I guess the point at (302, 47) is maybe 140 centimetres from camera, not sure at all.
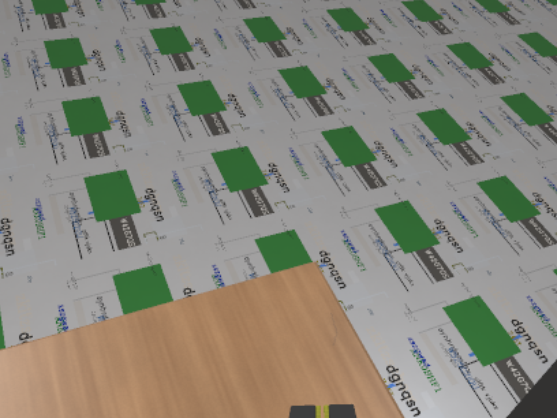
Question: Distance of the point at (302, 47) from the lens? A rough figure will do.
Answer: 166 centimetres

